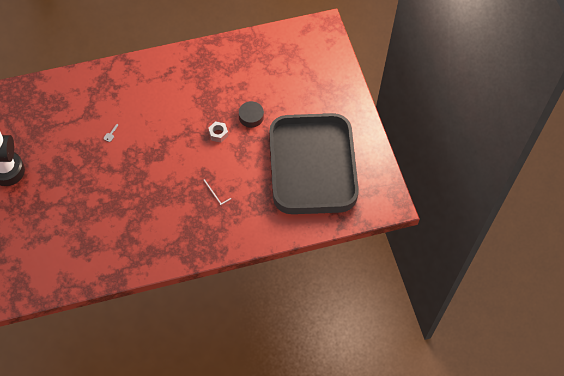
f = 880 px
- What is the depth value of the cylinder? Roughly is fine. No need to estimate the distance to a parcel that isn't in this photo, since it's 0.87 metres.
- 2 metres
